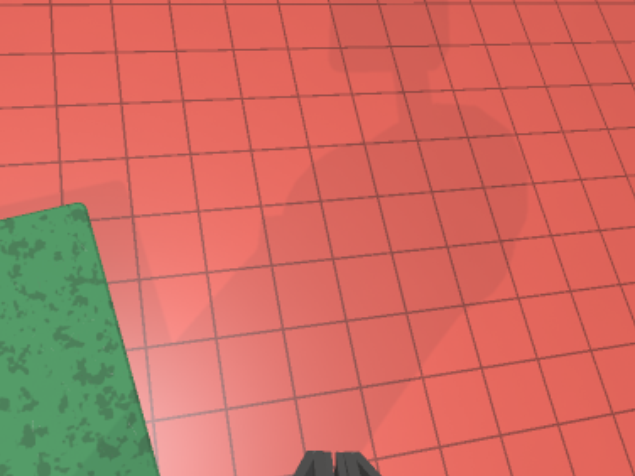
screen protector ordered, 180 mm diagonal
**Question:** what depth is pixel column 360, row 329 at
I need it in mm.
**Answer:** Approximately 260 mm.

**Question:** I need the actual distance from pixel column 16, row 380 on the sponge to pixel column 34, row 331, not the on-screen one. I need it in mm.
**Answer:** Approximately 16 mm.

